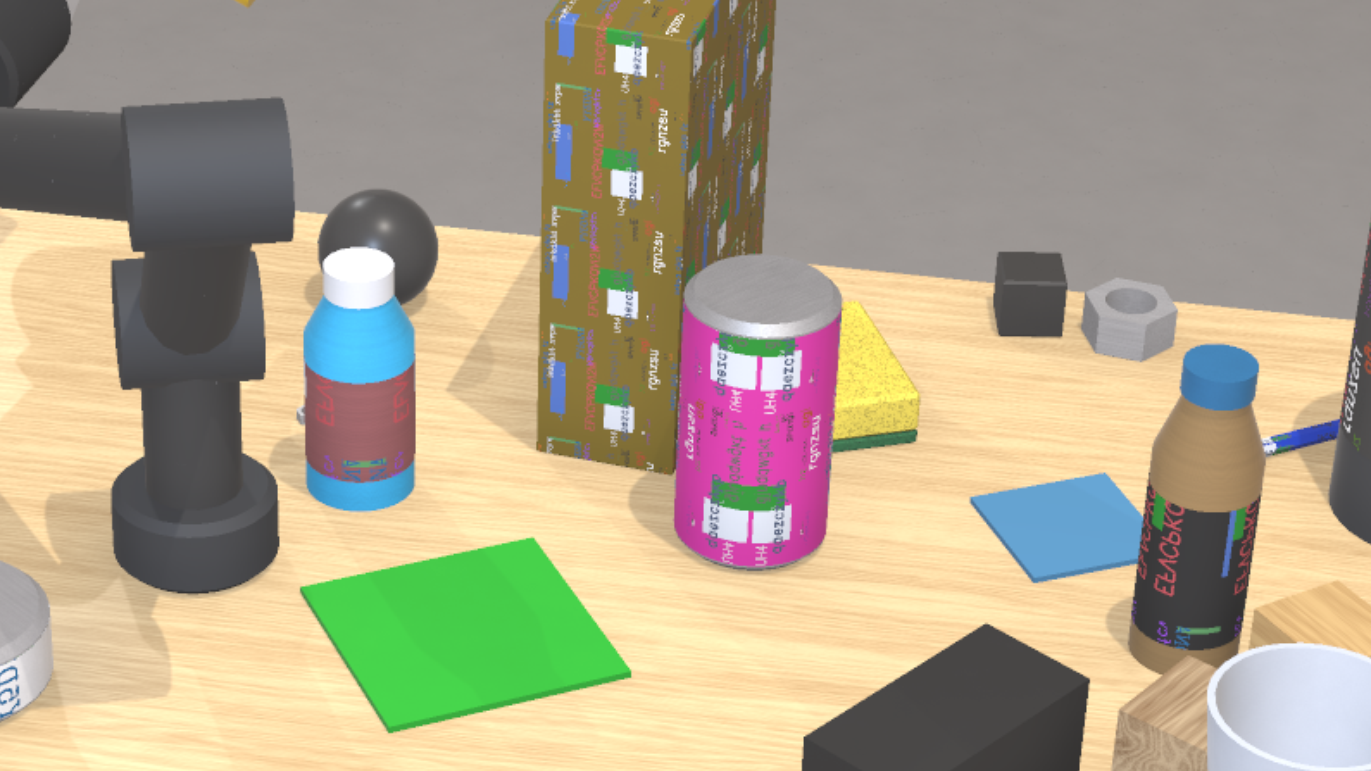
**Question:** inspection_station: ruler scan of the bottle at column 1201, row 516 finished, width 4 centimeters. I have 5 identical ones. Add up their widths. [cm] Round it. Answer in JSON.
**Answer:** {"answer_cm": 20}

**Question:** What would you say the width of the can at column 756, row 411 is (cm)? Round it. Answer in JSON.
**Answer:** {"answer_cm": 6}

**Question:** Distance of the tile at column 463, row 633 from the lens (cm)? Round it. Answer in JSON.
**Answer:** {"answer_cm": 141}

